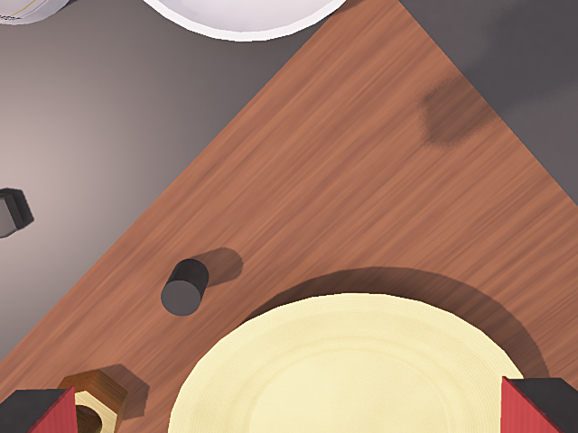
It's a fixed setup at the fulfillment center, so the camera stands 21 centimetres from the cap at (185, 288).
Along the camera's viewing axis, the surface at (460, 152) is 21.5 centimetres out.
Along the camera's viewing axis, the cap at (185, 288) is 21 centimetres out.
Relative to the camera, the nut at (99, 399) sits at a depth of 23.6 centimetres.
